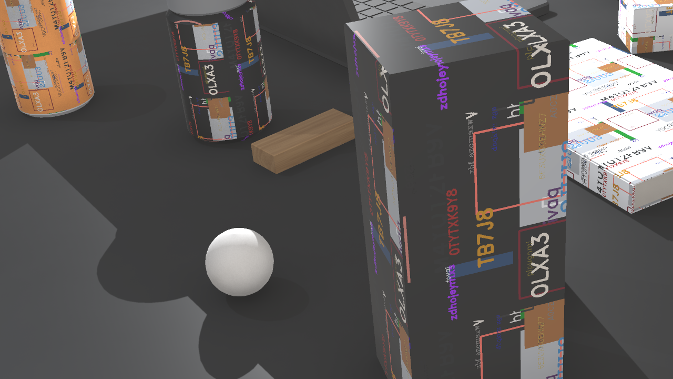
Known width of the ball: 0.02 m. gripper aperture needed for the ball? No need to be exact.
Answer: 0.02 m.
